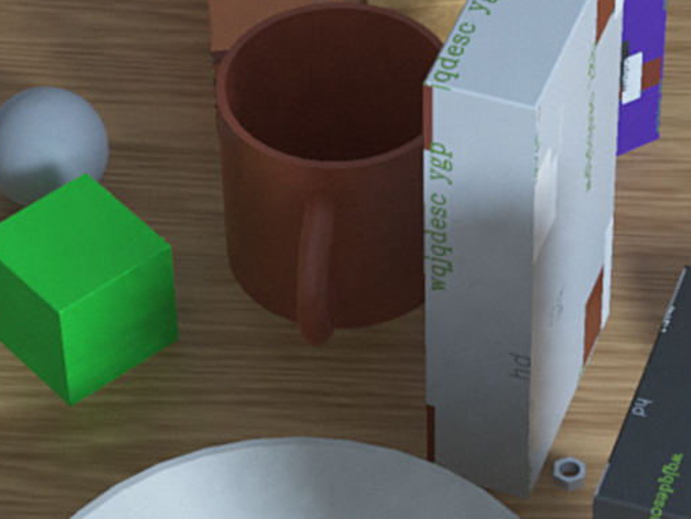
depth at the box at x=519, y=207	1.026 meters
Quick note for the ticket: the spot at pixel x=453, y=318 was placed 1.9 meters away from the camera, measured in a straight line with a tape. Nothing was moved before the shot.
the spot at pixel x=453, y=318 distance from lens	1.9 meters
